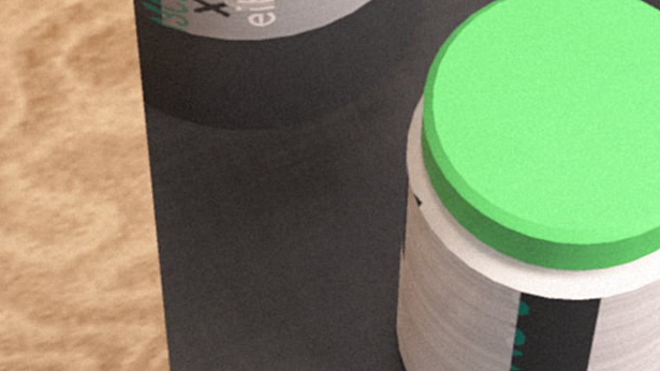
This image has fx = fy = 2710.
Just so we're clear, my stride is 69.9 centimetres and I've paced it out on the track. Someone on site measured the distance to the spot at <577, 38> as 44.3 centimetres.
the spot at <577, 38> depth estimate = 44.3 centimetres
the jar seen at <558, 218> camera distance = 42.6 centimetres
